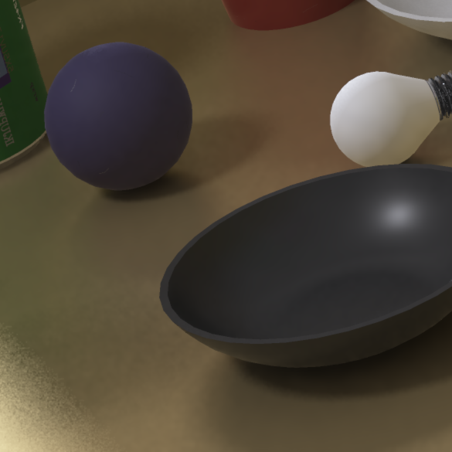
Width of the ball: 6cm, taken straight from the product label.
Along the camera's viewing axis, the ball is 181cm out.
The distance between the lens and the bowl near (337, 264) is 172cm.
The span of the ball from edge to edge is 6cm.
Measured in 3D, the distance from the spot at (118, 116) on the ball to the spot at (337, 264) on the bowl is 14cm.
